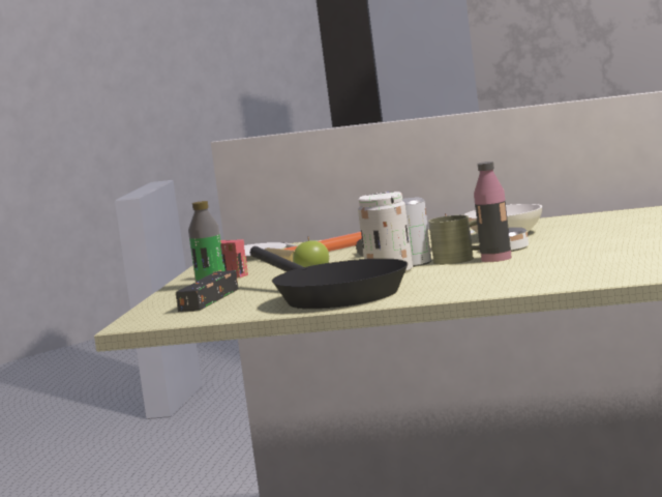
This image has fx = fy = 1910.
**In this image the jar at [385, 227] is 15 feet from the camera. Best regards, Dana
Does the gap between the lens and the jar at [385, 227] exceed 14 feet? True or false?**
True.

